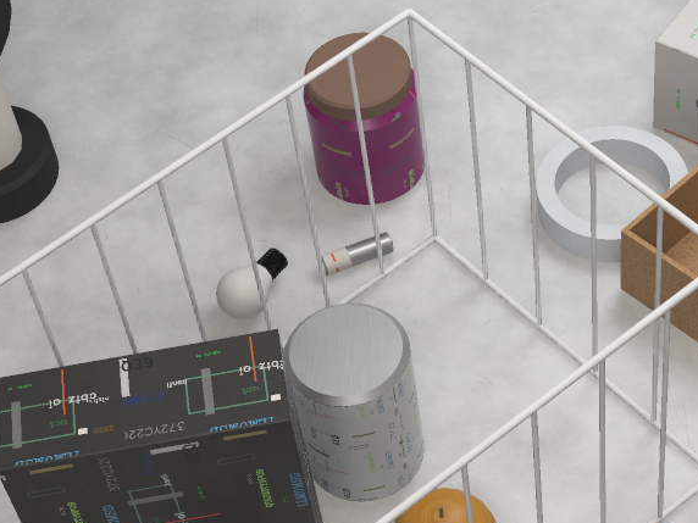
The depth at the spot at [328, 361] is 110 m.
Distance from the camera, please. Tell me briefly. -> It looks closer to 108 cm, so I'd double-check that 110 m.
